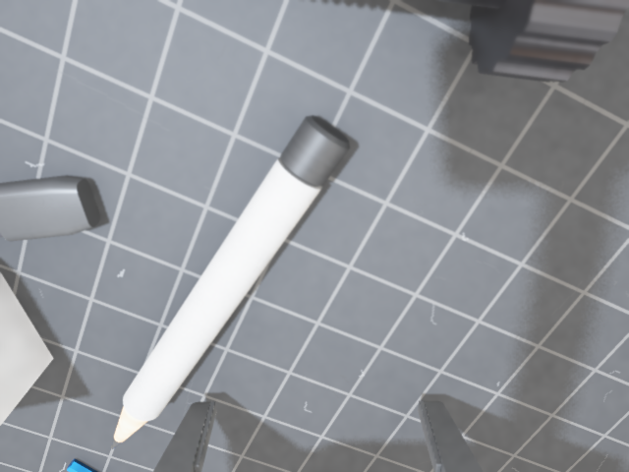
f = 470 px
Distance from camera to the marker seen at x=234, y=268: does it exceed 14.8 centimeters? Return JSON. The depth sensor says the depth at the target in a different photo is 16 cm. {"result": false}
